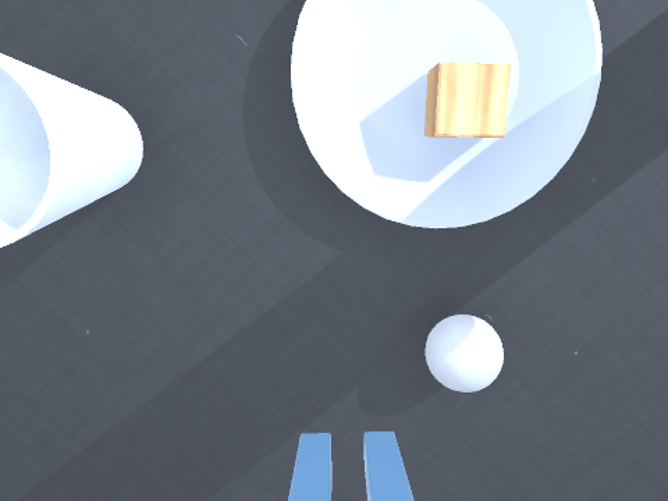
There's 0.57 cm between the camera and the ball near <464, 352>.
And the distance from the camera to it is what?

About 24.8 cm, going by the photo. Is 0.57 cm a typo?

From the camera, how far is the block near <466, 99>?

22.2 cm.

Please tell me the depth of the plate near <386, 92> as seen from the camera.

25.4 cm.

